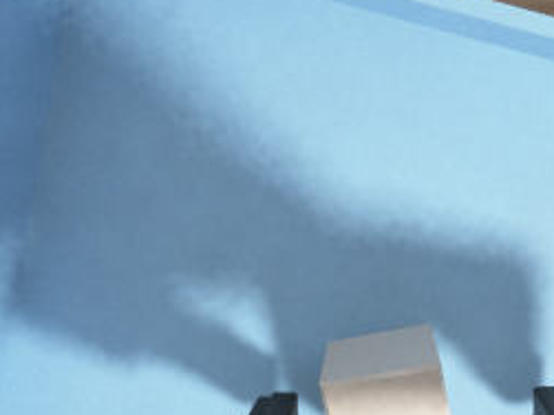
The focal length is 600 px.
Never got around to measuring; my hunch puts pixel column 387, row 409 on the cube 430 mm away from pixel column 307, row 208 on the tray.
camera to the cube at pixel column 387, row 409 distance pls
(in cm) 14.6 cm
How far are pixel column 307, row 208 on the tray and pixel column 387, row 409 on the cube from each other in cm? 6 cm
